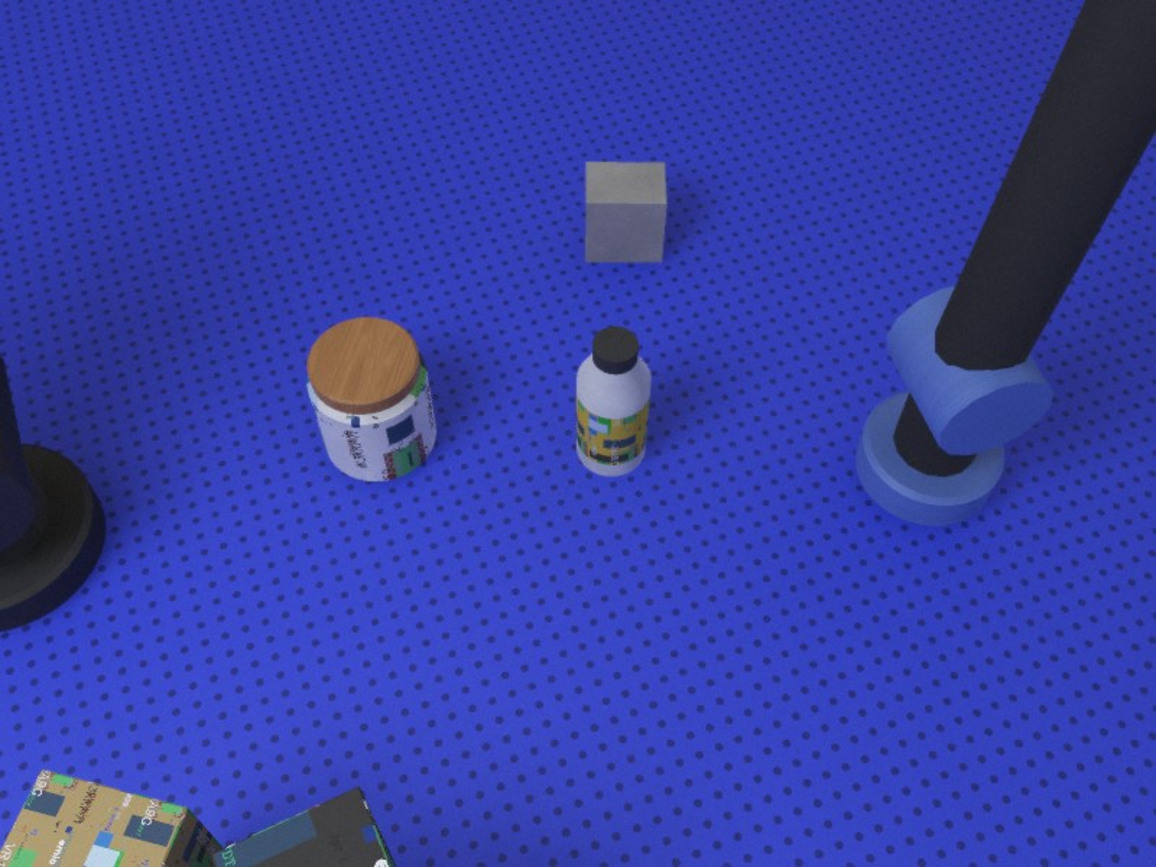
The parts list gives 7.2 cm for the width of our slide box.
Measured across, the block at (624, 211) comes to 6.1 cm.
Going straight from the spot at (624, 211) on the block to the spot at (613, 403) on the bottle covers 20.6 cm.
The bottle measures 4.7 cm across.
